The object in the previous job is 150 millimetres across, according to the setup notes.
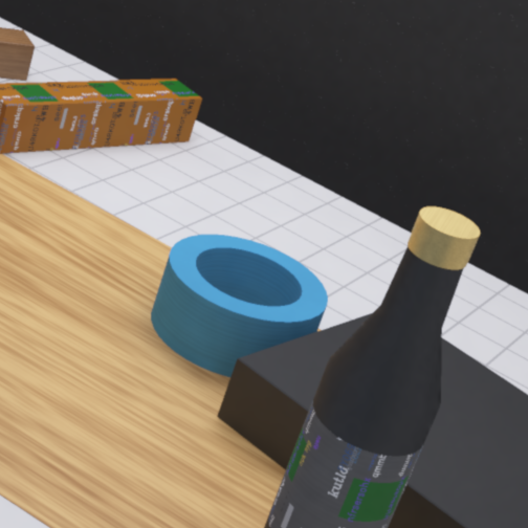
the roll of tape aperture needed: 108 millimetres
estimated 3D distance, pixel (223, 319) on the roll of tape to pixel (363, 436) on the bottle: 250 millimetres
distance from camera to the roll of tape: 949 millimetres
